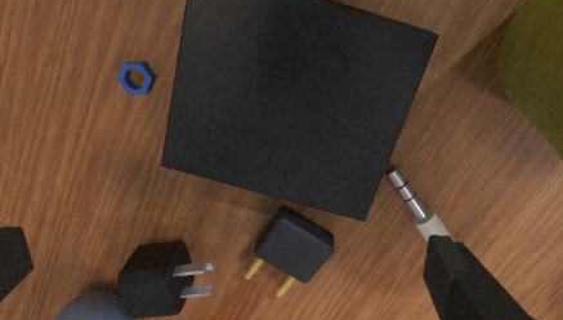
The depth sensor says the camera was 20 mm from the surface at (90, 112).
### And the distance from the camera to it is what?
About 20.5 cm, going by the photo. Is 20 mm a typo?

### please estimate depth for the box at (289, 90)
17 cm.

